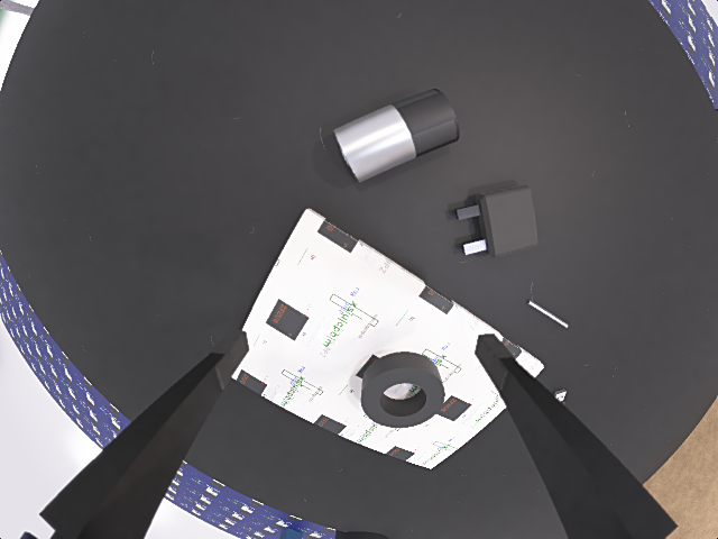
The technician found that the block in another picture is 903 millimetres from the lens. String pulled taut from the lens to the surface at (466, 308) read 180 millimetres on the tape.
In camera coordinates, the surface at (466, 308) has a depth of 180 millimetres.
